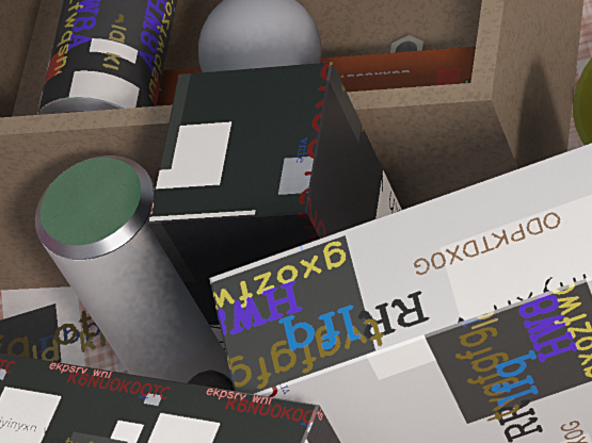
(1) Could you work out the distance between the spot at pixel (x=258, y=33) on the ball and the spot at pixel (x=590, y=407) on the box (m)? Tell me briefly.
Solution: 0.352 metres or so.
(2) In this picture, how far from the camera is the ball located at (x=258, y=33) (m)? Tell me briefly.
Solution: Close to 1.171 metres.
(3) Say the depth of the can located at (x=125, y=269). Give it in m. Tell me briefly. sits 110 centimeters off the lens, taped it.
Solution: 1.1 metres.
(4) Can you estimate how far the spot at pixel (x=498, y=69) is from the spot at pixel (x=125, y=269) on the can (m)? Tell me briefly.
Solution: Straight line: 0.179 metres.
